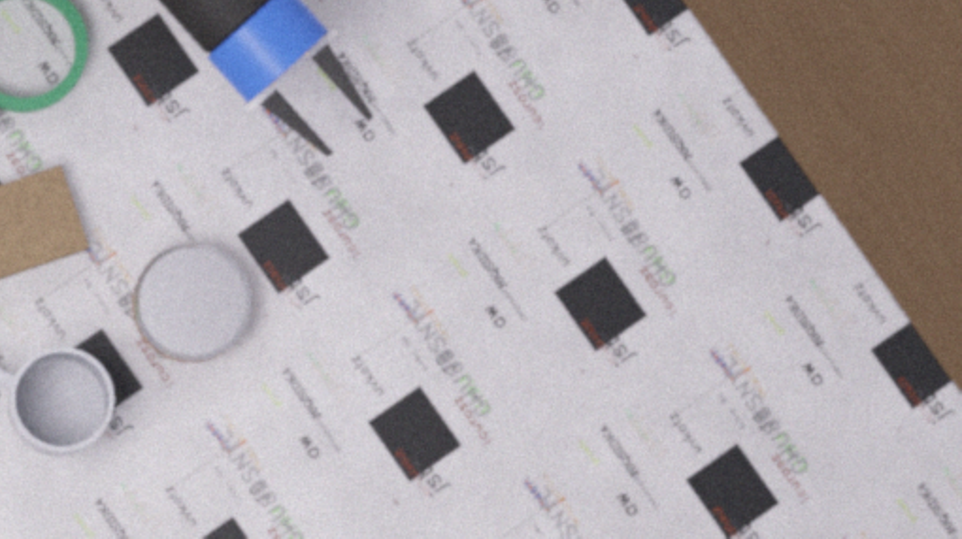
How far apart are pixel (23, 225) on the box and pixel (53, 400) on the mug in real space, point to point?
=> 0.13 m
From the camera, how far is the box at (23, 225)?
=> 4.73 m
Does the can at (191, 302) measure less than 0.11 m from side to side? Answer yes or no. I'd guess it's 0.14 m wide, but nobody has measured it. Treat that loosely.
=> Yes
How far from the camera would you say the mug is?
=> 4.74 m
